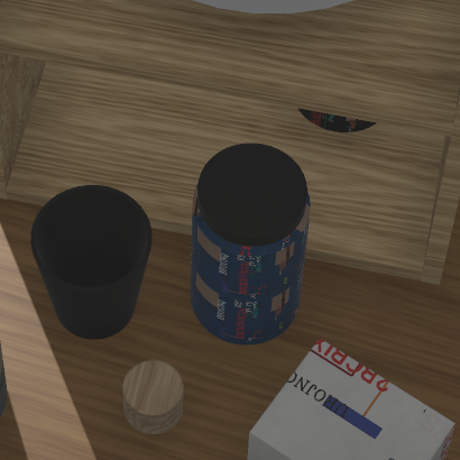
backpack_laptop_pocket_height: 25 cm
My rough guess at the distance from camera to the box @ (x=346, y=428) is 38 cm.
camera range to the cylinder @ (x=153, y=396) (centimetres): 127
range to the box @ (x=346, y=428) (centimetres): 123
